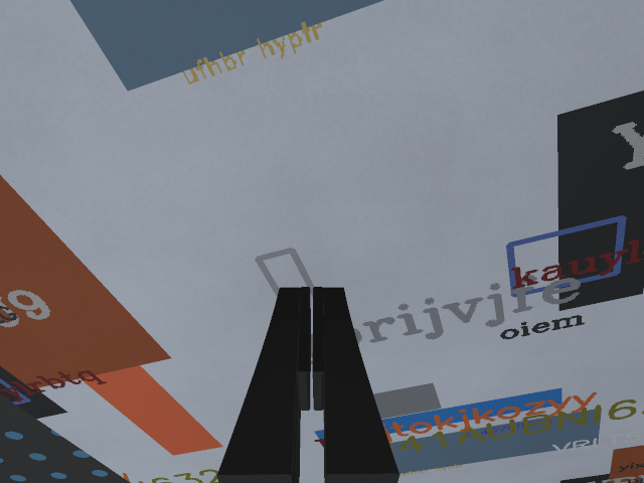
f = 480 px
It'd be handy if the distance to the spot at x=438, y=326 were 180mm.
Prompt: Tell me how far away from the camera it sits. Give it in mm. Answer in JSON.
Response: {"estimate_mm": 127}

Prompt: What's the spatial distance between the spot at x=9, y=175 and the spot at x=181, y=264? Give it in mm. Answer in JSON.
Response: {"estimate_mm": 38}

